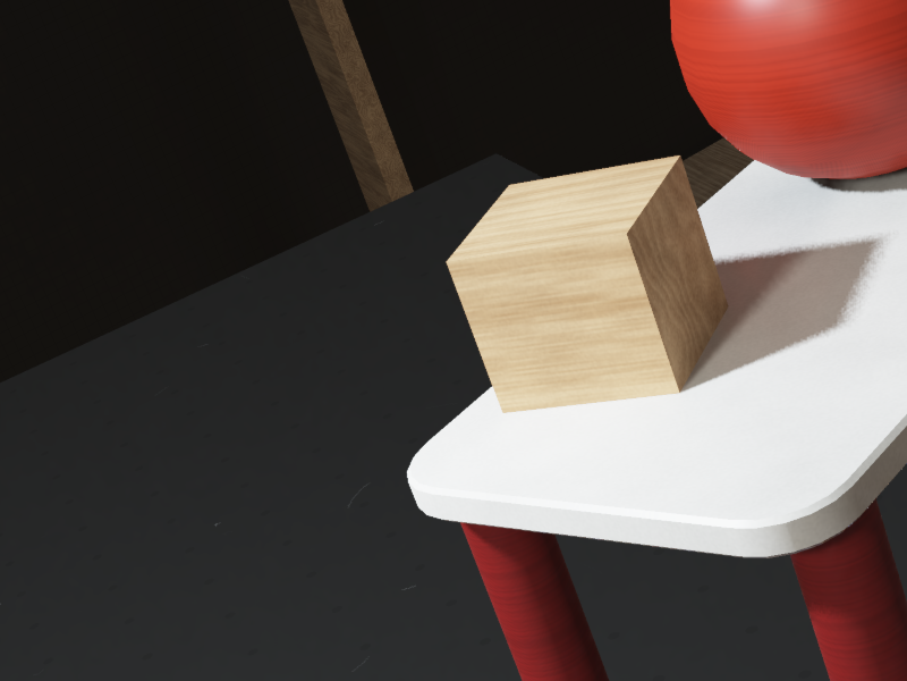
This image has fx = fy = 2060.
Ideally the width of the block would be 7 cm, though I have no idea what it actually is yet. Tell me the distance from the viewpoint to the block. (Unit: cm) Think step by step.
True size ≈ 5.5 cm
Edges: (465, 311), (716, 267)
Size in pixels = sqrt((716 - 465)^2 + (311 - 267)^2) = 255 px
Depth = focal length * true size / size in pixels = 2060 * 5.5 / 255 = 44.4 cm
